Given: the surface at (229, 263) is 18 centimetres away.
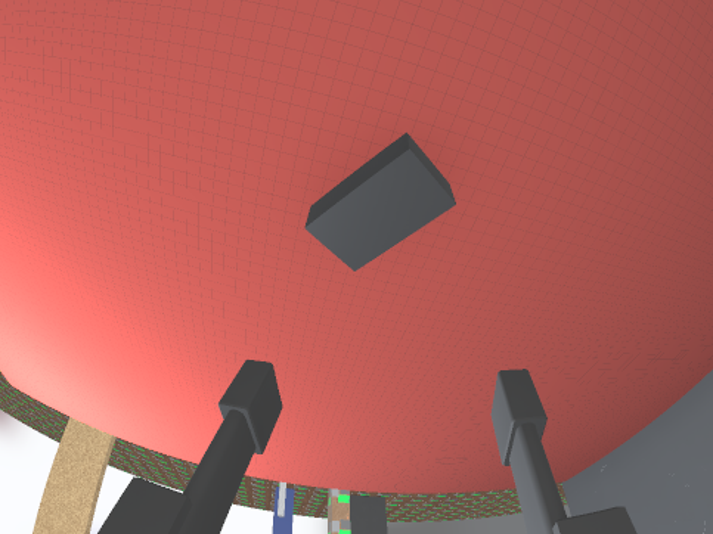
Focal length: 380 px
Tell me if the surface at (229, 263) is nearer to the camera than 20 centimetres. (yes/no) Yes.
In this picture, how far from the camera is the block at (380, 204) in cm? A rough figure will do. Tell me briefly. Depth: 14 centimetres.
